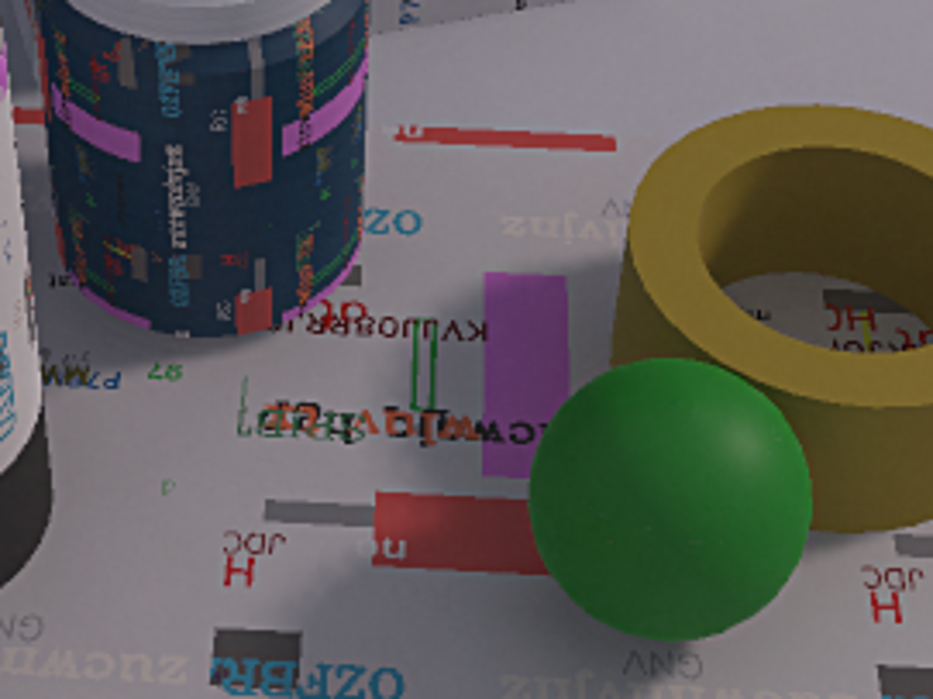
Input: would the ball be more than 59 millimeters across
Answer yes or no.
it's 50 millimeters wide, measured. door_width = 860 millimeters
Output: No.
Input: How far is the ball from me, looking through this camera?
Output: About 389 millimeters.
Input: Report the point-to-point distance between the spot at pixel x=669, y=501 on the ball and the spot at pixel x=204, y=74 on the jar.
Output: About 117 millimeters.
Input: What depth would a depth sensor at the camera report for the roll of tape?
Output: About 481 millimeters.
